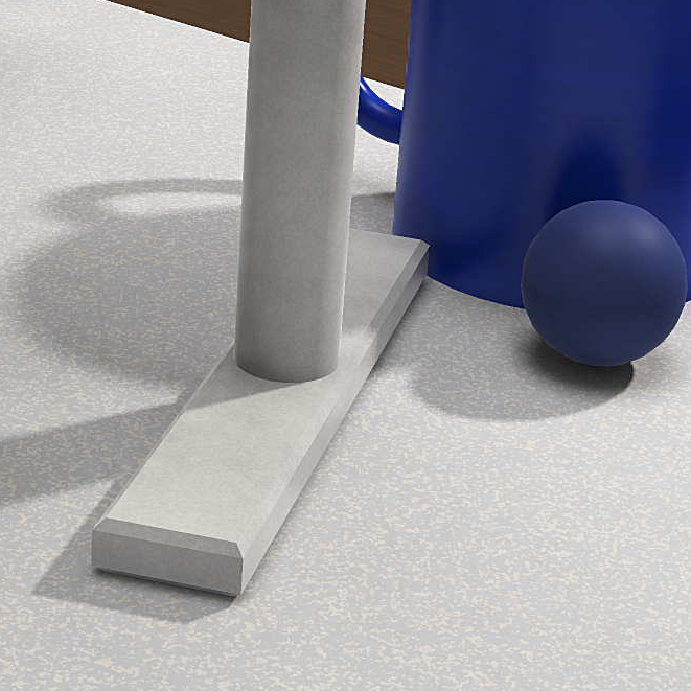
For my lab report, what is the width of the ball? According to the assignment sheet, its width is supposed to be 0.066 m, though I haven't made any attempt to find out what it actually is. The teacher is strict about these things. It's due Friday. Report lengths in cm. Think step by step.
Depth ≈ 49.1 cm
Opposite edges: (521, 282), (686, 282)
Apparent size = 686 - 521 = 165 px
Focal length ≈ 2080 px
Physical size = depth × apparent size / focal length = 49.1 × 165 / 2080 = 3.9 cm
